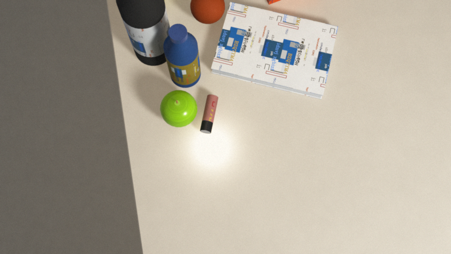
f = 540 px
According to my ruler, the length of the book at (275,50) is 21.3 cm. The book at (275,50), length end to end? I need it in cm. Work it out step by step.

True size ≈ 21.3 cm (given)
No estimate is needed, so the answer is 21.3 cm.
